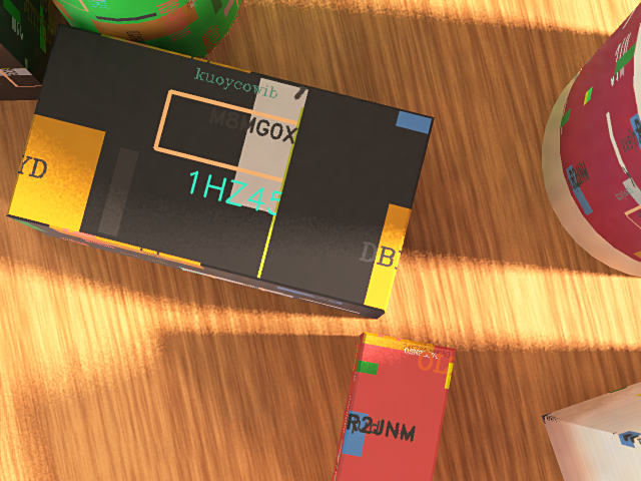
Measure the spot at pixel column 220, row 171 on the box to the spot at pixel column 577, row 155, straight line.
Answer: roughly 11.3 centimetres
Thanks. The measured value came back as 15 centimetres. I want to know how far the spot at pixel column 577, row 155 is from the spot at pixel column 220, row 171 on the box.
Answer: The stated value is 15 centimetres.
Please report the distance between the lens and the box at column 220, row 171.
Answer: Depth: 59.8 centimetres.
